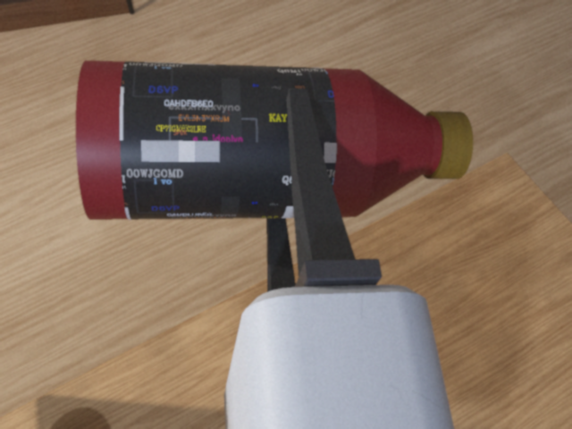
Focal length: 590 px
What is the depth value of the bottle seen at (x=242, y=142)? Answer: 217 millimetres
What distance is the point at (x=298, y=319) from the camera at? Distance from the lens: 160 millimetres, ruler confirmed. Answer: 160 millimetres
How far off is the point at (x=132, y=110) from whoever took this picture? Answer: 227 millimetres
